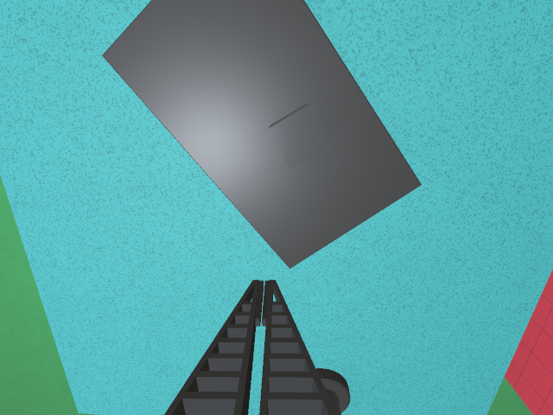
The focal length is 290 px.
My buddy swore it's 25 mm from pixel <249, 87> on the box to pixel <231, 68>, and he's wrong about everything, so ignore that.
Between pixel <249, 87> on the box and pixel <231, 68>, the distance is 19 mm.
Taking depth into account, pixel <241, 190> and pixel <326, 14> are 190 mm apart.
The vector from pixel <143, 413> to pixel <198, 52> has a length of 588 mm.
